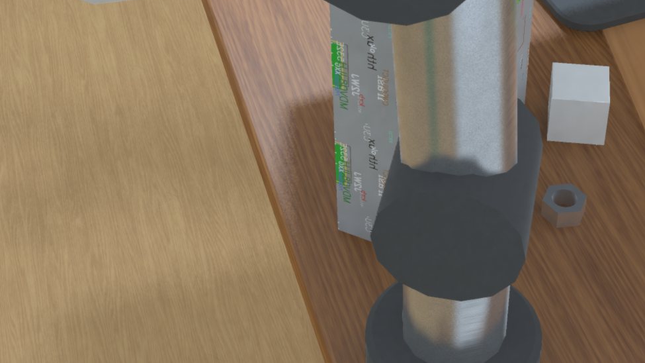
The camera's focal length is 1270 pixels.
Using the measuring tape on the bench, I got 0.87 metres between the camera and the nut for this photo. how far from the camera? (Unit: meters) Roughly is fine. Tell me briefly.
0.87 metres, as you mentioned.
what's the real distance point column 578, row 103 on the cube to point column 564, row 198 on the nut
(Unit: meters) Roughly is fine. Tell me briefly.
It comes to 0.07 metres.
